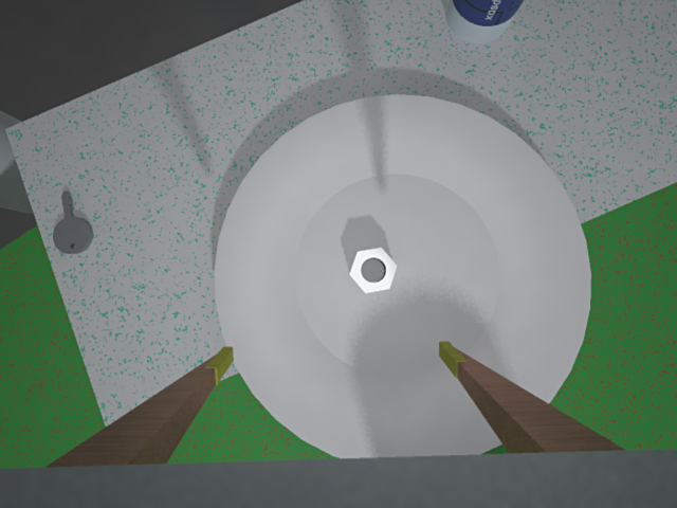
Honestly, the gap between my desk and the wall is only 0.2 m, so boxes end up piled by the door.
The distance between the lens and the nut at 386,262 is 0.197 m.
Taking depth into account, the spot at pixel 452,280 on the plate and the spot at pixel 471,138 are 0.094 m apart.
